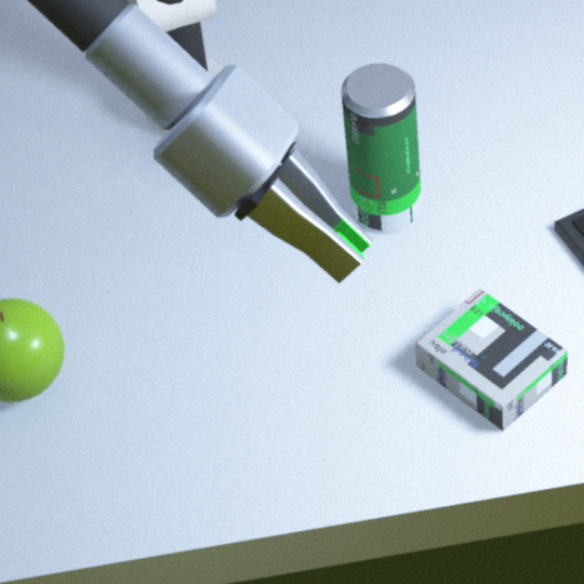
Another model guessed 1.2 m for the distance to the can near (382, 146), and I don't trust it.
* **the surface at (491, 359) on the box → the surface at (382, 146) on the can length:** 0.17 m
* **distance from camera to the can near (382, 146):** 1.59 m
